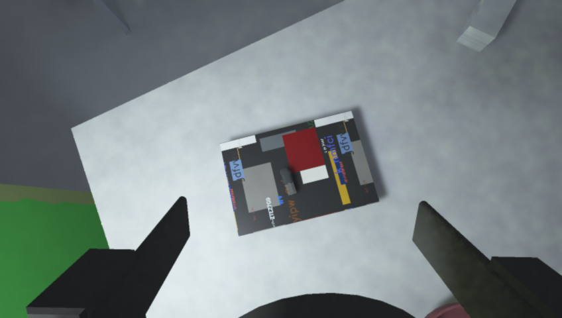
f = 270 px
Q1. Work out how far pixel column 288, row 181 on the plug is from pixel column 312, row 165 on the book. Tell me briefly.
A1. Estimated: 4.2 cm.

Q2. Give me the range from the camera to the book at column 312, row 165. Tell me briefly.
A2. Estimated at 38.5 cm.

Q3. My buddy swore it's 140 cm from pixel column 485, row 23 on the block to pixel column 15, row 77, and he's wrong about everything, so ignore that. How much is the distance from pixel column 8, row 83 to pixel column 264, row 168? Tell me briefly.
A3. 195 cm

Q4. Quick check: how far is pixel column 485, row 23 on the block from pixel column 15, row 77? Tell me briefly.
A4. About 214.5 cm apart.

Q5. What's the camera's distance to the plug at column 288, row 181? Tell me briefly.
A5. Around 37 cm.

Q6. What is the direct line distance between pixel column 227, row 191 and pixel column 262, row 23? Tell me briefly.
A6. About 135.5 cm.

